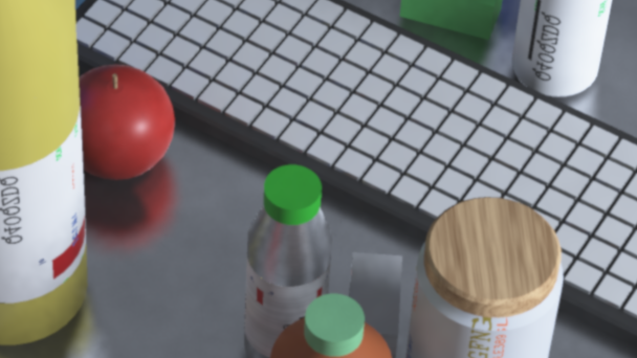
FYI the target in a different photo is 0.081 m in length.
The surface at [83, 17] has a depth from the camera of 1.57 m.
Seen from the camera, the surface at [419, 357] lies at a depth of 1.36 m.
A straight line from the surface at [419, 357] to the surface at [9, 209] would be 0.23 m long.
